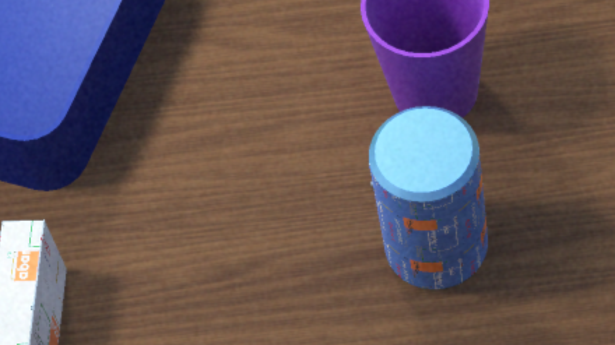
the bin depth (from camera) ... 1.49 m
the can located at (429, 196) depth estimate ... 1.27 m
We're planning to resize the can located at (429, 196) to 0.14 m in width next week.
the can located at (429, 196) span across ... 0.06 m
